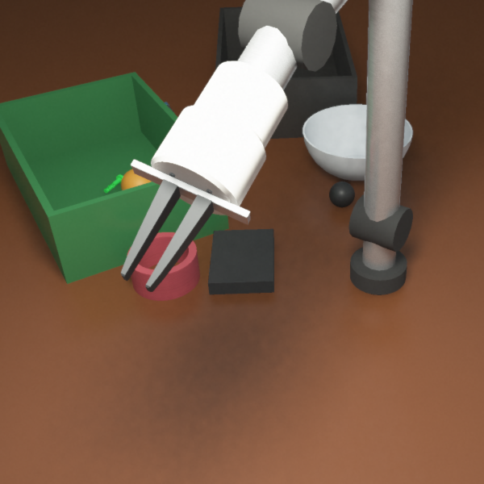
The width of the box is 0.09 meters.
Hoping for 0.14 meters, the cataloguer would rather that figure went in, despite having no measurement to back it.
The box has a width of 0.09 meters.
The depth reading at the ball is 1.18 meters.
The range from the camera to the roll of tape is 1.02 meters.
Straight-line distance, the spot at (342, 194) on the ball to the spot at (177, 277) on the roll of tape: 0.32 meters.
